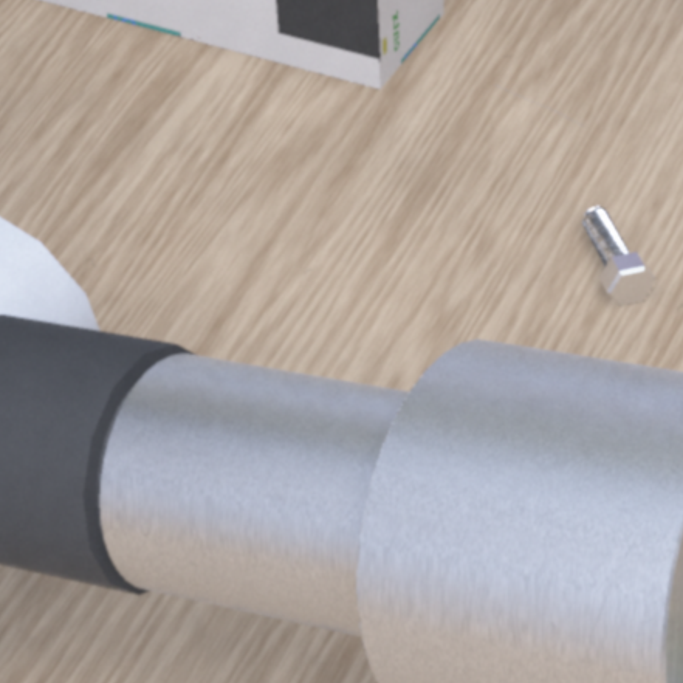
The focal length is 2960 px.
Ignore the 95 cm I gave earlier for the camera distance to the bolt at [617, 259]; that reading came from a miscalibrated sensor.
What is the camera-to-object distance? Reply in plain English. The camera is separated from the bolt at [617, 259] by 80.5 cm.
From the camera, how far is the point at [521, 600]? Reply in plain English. Along the camera's viewing axis, the point at [521, 600] is 52.4 cm out.
